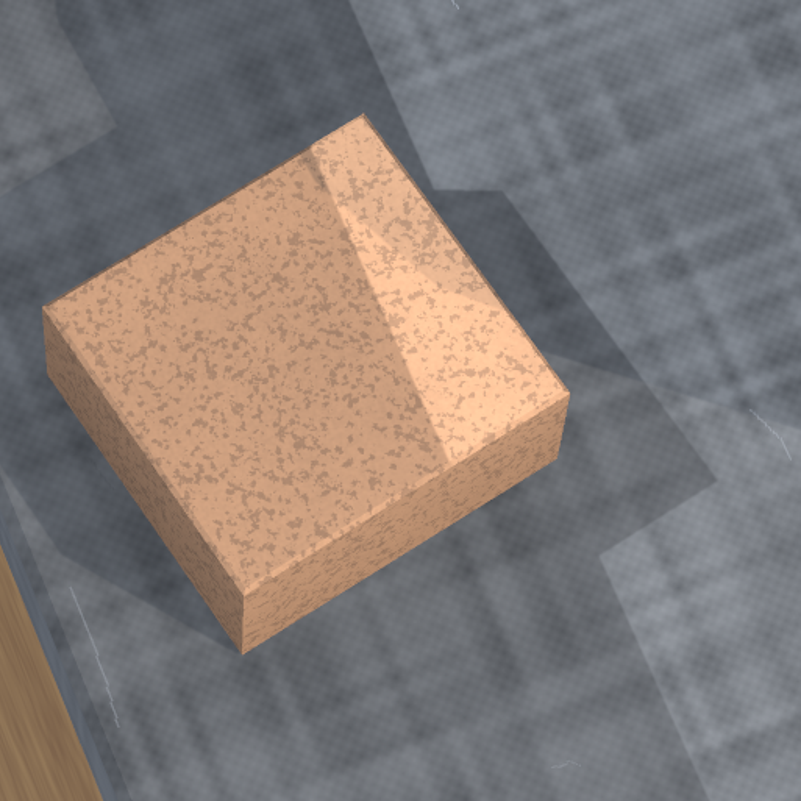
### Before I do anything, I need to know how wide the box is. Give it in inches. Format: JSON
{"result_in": 2.8}

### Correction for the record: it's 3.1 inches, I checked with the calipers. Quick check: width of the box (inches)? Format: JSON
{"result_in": 3.1}

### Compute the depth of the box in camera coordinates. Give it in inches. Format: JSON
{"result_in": 33.7}

